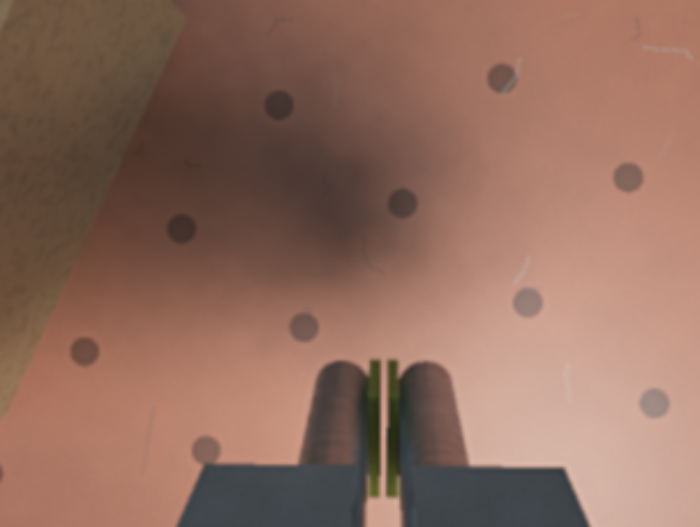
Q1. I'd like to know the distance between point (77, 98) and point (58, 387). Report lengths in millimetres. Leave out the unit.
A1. 84

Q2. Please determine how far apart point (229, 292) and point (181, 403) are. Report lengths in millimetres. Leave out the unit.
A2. 34

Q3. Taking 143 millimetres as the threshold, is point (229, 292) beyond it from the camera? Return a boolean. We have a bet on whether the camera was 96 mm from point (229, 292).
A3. true

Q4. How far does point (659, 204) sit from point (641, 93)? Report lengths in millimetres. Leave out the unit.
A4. 31

